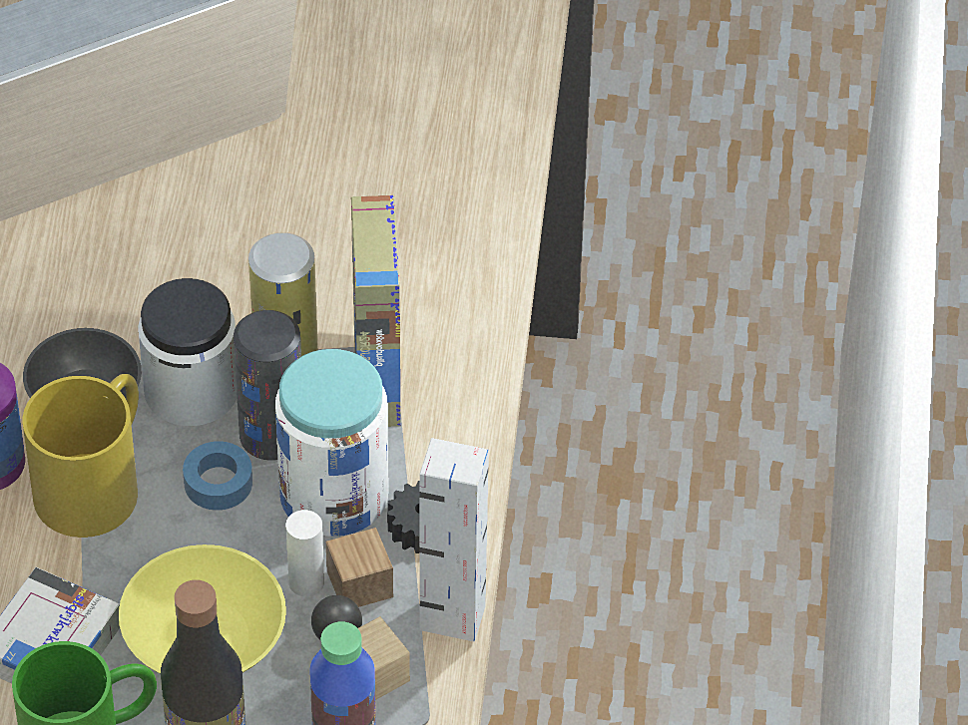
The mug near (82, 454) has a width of 0.08 meters.
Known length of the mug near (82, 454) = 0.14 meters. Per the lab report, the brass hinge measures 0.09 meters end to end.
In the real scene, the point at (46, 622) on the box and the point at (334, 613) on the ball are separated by 0.24 meters, point to point.
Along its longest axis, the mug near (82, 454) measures 0.14 meters.
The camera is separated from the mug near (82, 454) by 3.35 meters.
